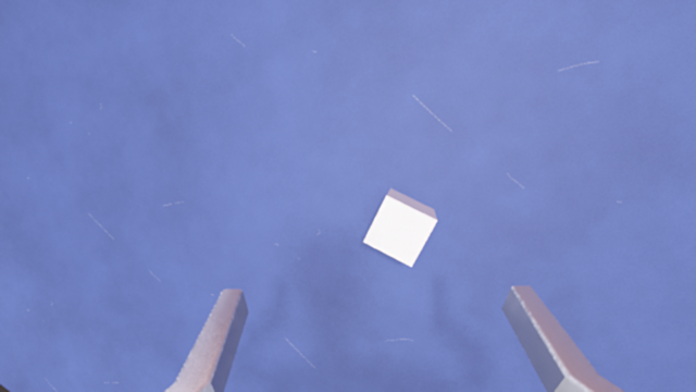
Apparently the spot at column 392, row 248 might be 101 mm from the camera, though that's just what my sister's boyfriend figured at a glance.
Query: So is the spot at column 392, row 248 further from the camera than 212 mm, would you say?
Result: no
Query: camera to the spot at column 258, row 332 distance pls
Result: roughly 201 mm
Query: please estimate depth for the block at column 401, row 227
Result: roughly 141 mm
